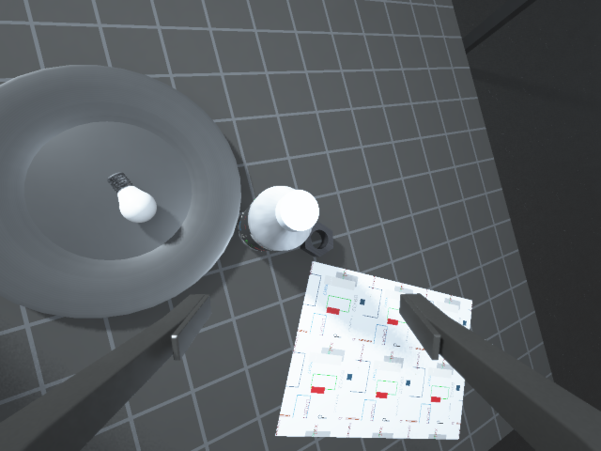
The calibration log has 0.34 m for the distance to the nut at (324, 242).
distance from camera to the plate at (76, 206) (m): 0.259
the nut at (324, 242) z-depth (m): 0.34
